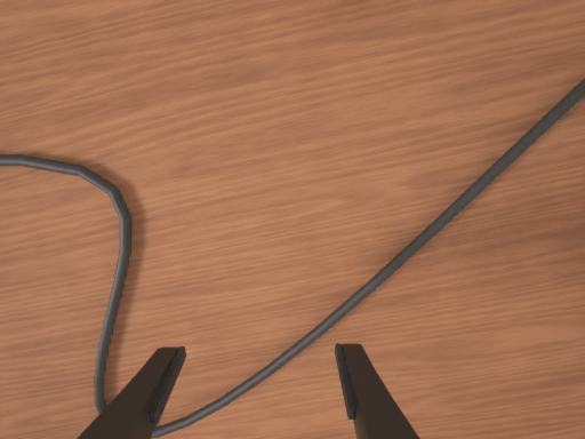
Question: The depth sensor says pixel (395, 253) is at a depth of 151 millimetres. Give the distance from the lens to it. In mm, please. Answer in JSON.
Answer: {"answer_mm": 151}

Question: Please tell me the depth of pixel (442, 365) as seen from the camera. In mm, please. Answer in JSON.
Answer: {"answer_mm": 169}

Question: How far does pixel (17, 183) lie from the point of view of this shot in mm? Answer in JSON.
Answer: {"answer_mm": 143}

